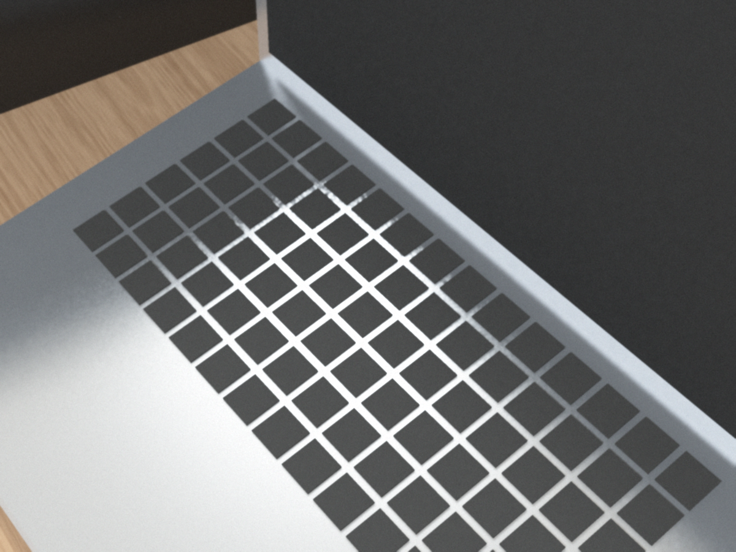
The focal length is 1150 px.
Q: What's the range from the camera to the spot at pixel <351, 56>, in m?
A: Looks like 0.487 m.
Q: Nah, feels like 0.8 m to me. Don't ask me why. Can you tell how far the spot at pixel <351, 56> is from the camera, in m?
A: Maybe 0.487 m.
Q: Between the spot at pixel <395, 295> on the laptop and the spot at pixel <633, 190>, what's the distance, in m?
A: Somewhere around 0.117 m.
